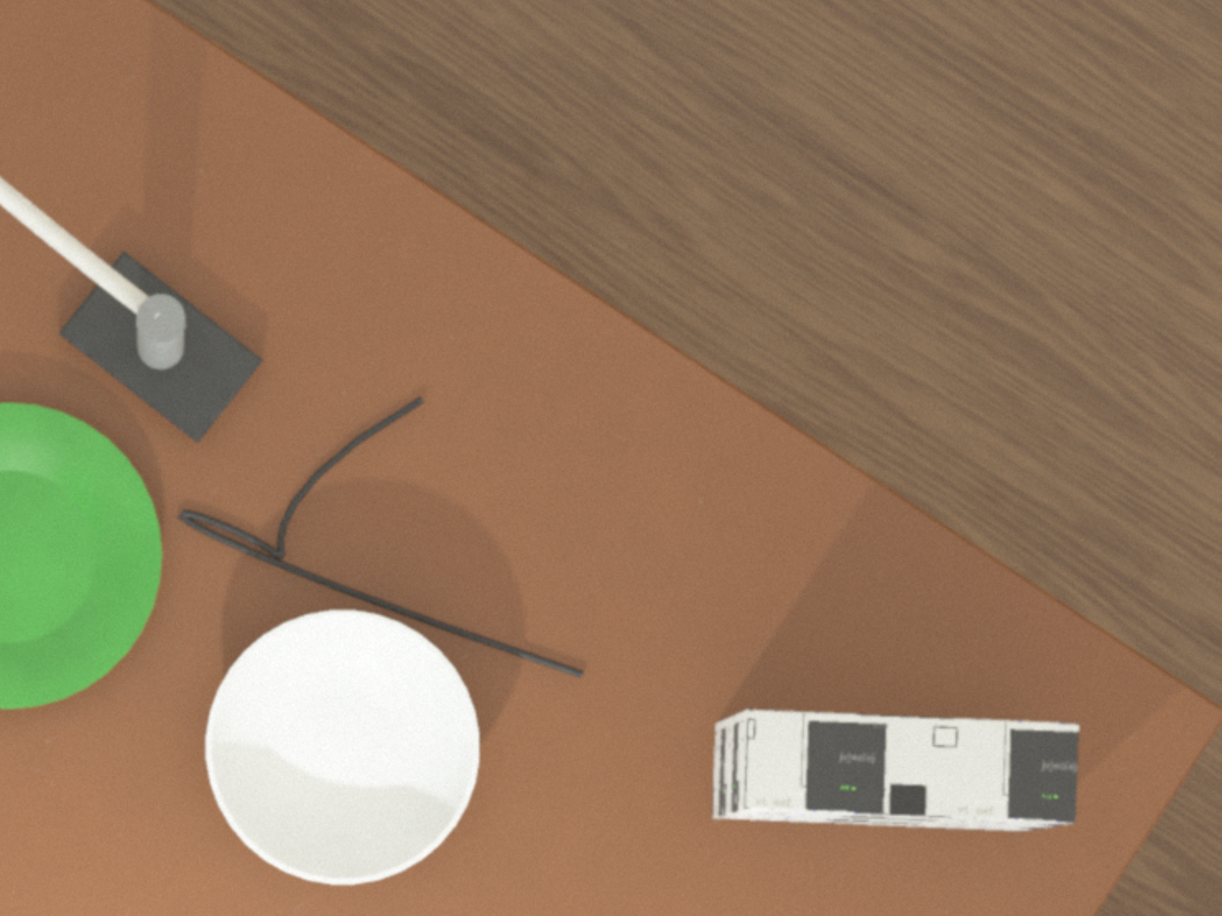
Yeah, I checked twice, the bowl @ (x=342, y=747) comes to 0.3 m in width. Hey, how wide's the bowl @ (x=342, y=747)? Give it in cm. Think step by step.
Physical size ≈ 30.0 cm (given)
No estimate is needed, so the answer is 30.0 cm.
